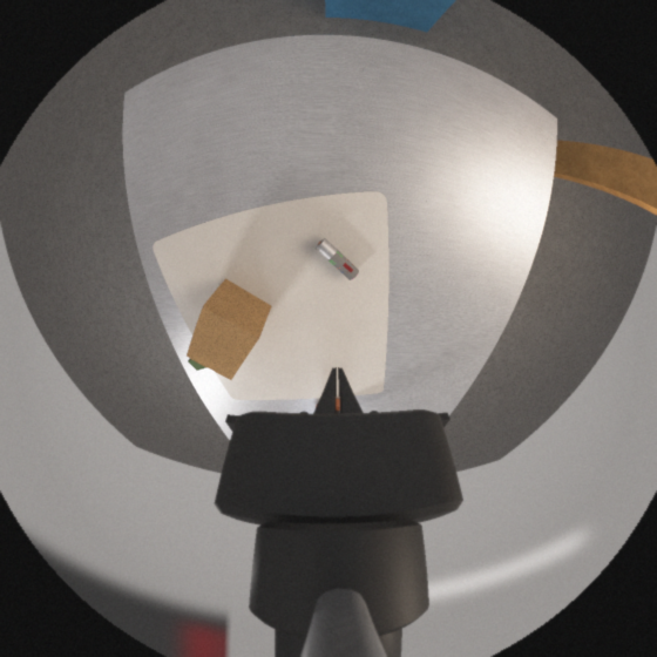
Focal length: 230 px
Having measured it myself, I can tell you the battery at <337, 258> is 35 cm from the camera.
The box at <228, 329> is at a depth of 34 cm.
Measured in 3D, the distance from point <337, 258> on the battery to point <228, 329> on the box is 21 cm.
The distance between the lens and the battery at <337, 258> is 35 cm.
